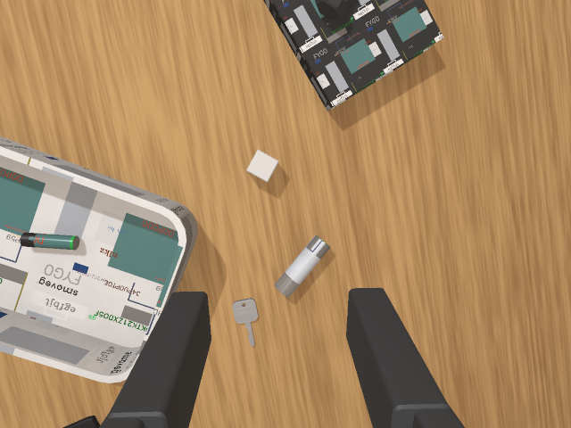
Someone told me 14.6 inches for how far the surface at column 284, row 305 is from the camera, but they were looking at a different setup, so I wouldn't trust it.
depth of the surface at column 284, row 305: 15.3 inches.
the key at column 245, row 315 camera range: 15.1 inches.
